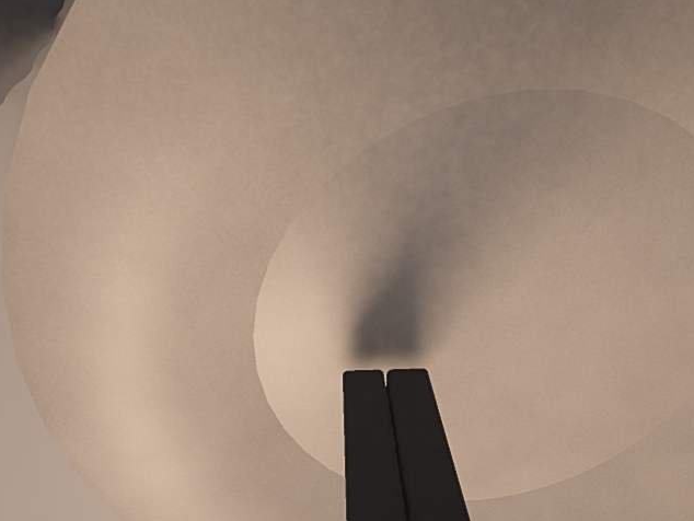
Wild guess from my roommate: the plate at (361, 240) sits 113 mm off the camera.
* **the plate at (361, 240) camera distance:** 93 mm
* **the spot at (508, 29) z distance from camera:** 72 mm
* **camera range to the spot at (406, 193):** 89 mm
